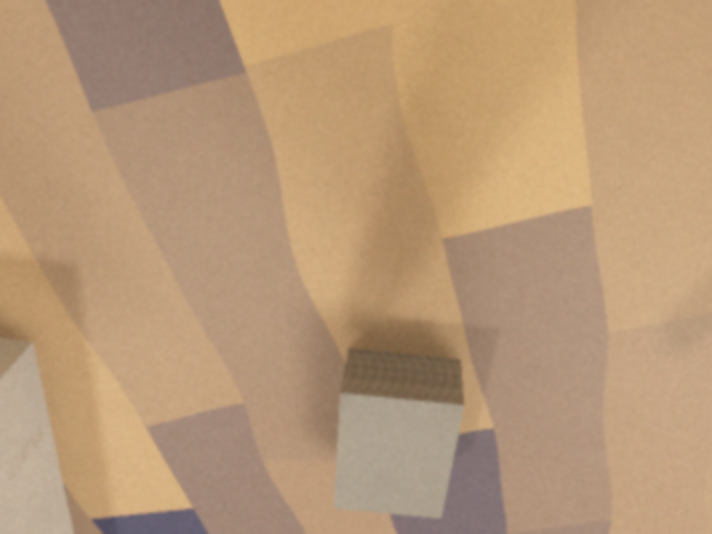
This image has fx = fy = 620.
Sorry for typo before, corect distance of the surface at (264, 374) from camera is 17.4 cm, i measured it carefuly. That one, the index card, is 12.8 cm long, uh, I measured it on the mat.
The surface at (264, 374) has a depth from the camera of 17.4 cm.
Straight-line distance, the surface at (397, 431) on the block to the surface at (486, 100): 8.2 cm.
